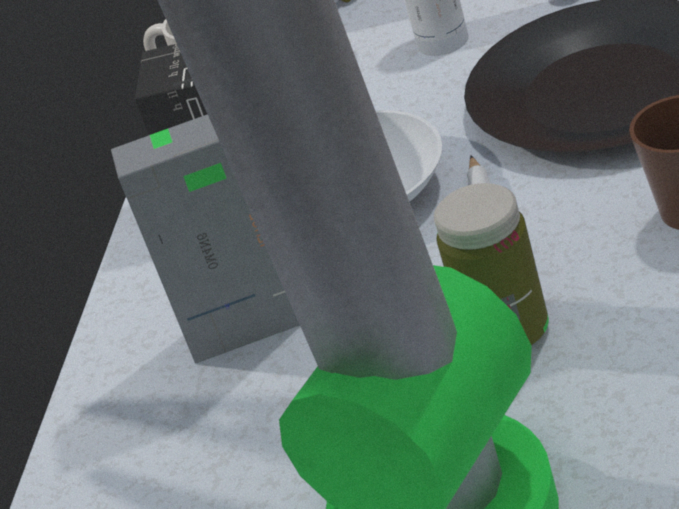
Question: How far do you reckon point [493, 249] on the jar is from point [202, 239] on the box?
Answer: 21.1 cm

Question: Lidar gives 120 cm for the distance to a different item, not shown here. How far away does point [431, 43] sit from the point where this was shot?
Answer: 149.2 cm

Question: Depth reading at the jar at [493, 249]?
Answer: 110.8 cm

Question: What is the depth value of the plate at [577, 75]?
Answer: 140.9 cm

